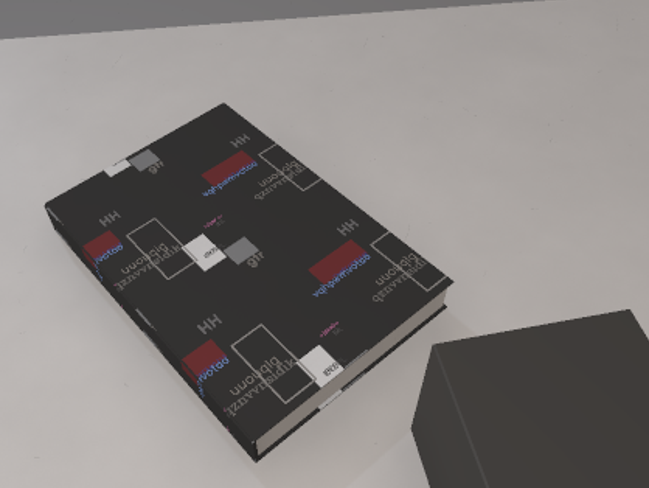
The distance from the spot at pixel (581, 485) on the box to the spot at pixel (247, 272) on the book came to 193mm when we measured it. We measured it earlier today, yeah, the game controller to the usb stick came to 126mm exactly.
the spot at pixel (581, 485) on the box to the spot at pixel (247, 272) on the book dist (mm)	193
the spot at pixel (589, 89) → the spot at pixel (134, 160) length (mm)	317
